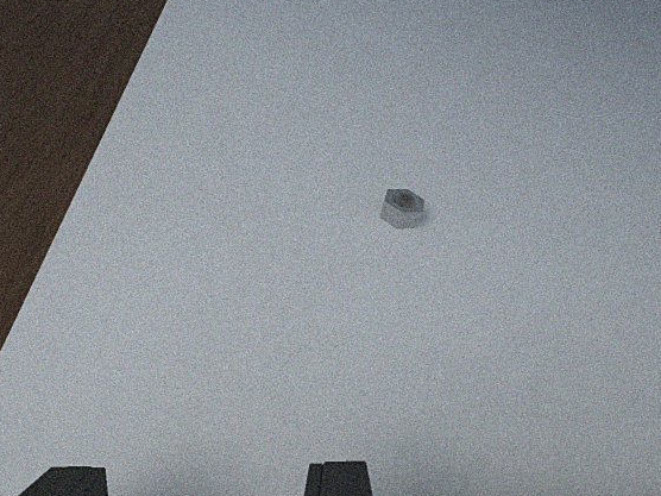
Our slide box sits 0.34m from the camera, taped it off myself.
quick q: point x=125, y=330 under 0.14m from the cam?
No
